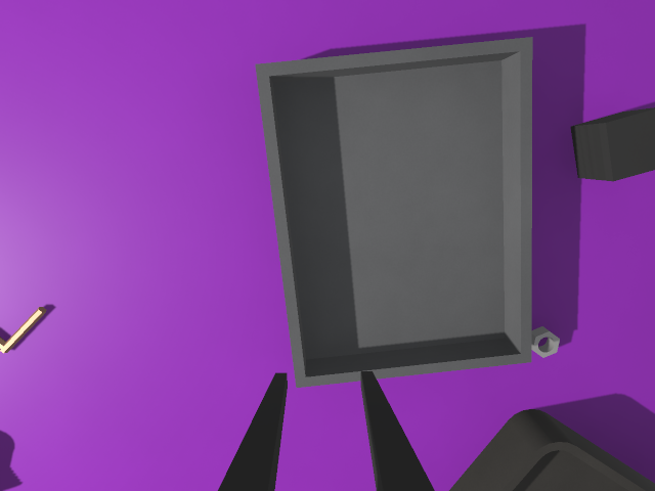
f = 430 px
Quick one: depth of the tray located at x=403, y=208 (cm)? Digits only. 20.6
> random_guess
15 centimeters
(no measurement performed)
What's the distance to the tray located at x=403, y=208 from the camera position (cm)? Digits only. 20.6
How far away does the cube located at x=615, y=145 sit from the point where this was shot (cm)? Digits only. 18.1
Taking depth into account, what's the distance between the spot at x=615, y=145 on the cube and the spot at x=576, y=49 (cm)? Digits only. 5
